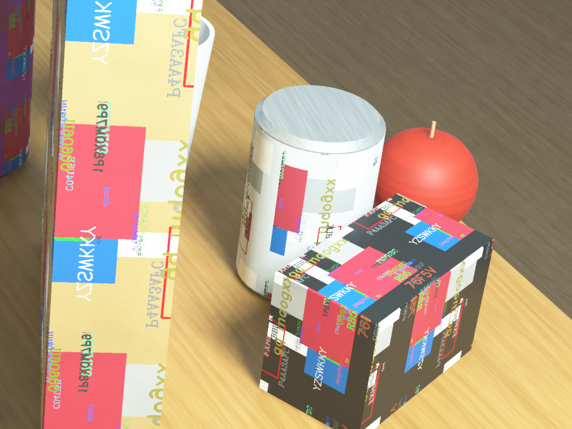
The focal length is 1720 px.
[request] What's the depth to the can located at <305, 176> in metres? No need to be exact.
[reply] 0.94
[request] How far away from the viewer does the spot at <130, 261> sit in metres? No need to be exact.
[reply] 0.77
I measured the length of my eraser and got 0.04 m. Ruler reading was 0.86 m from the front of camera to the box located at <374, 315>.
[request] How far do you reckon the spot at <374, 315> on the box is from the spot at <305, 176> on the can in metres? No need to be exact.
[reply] 0.11
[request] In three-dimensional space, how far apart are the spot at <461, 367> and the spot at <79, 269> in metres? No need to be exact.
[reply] 0.28
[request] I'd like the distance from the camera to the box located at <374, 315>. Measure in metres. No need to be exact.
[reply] 0.86
